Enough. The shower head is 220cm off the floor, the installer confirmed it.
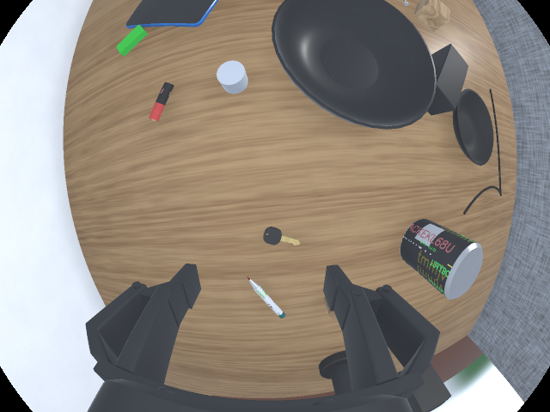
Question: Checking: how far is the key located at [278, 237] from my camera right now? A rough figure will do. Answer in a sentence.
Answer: The camera is 24cm from the key located at [278, 237].

